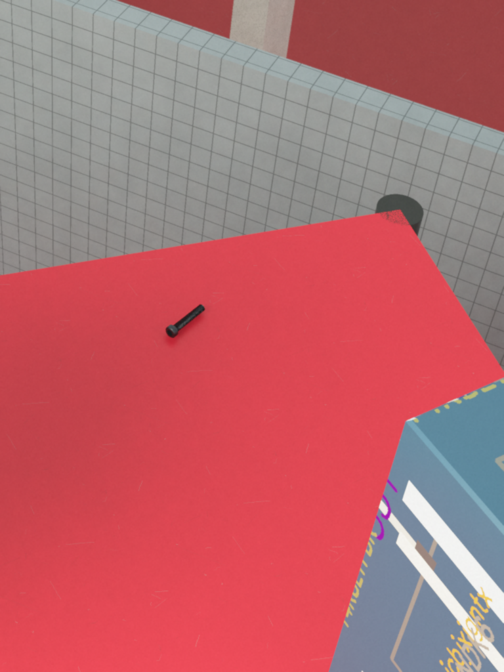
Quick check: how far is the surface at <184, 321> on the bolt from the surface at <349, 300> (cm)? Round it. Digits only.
7

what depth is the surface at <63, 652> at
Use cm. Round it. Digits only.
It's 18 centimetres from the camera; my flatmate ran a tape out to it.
18

